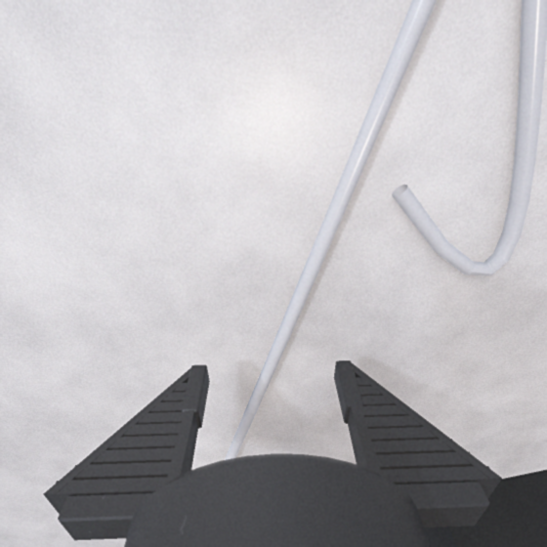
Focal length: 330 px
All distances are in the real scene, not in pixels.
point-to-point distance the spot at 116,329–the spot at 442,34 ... 16 centimeters
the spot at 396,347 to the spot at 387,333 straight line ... 1.1 centimeters
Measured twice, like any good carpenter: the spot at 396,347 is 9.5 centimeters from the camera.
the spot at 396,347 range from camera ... 9.5 centimeters
